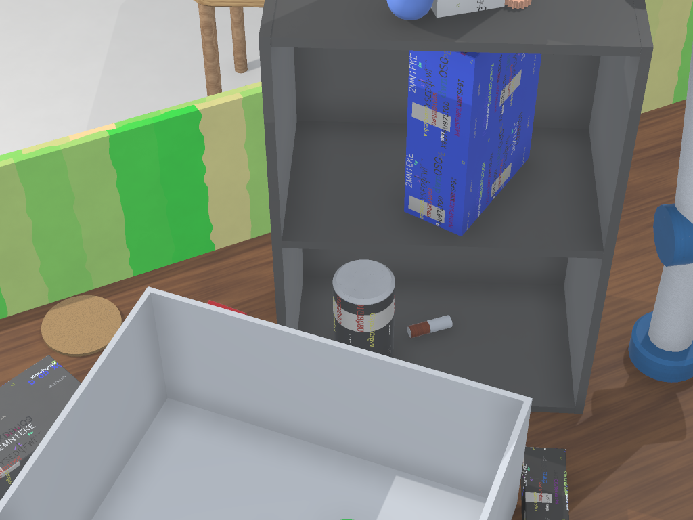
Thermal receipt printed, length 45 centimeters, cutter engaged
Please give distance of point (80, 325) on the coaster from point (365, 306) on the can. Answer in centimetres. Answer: 35.7 centimeters
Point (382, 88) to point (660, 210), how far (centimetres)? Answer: 31.1 centimeters
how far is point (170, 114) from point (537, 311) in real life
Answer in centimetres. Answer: 49.2 centimeters
